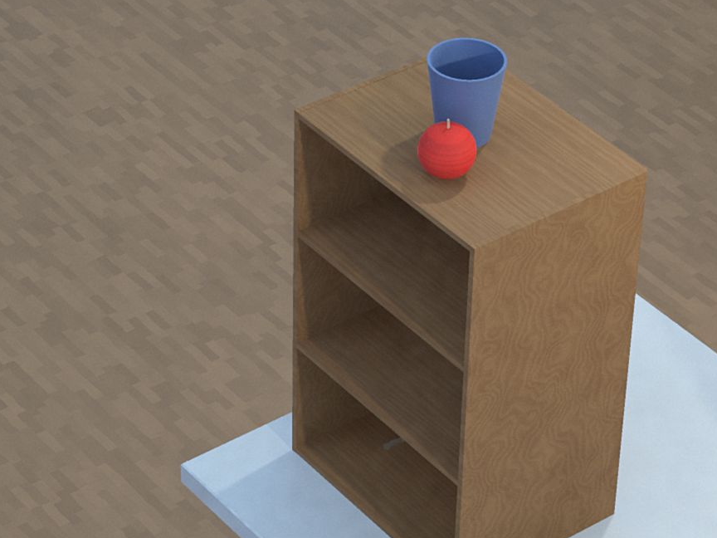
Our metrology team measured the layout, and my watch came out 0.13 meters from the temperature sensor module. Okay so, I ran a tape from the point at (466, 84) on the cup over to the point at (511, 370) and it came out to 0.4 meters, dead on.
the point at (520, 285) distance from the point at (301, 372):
0.5 meters
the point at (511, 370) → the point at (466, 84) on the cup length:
0.4 meters
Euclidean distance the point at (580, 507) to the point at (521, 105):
0.6 meters
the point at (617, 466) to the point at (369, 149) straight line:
0.6 meters
